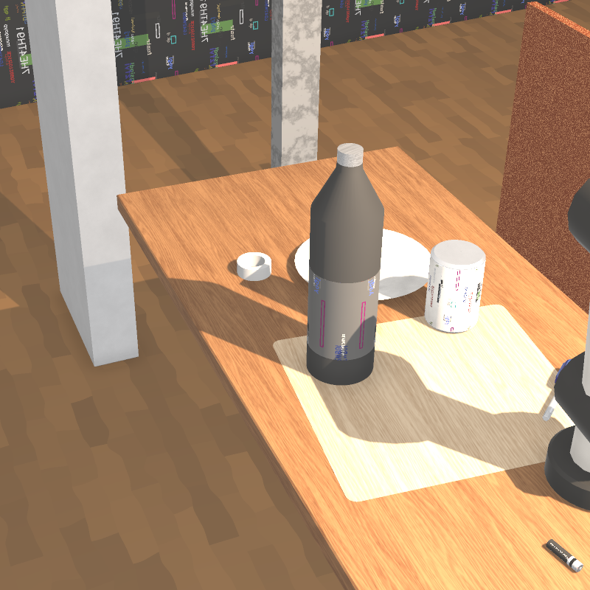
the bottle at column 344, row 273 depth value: 128.9 cm.
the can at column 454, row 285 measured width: 7.1 cm.
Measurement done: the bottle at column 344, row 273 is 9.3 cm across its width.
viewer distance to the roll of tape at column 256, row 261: 175.7 cm.
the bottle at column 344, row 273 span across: 9.3 cm.
